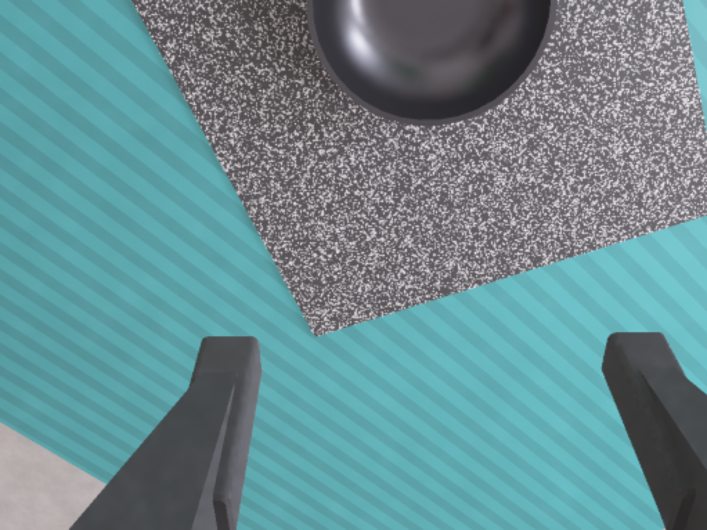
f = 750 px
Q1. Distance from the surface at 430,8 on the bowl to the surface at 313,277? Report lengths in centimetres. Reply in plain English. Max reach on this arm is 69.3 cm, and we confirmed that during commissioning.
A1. About 17.2 cm apart.

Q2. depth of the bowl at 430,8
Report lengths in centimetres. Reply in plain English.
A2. Roughly 36.2 cm from the viewpoint.

